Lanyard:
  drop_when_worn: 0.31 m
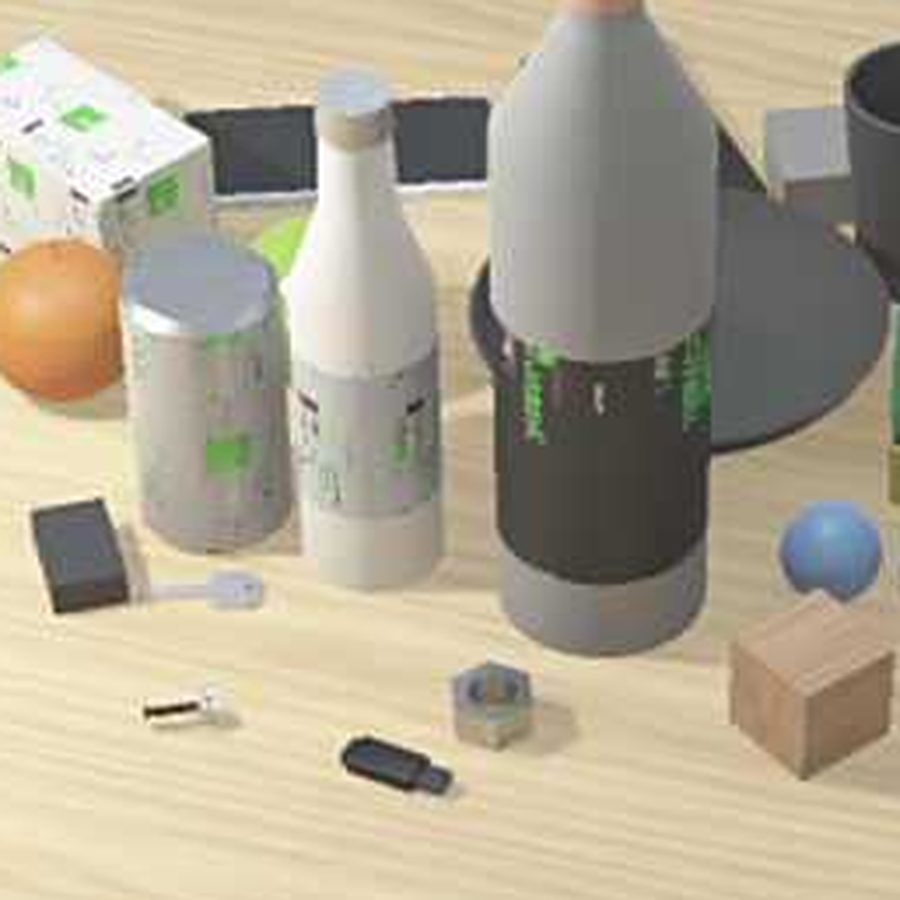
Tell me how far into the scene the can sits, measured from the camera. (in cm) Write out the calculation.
Physical span ≈ 6.3 cm
Edge pixels: (133, 400), (286, 390)
Span in pixels = √((286 - 133)² + (400 - 390)²) = 153 px
Focal length ≈ 4340 px
Depth = focal length · physical span / span in pixels = 4340 · 6.3 / 153 = 178.7 cm
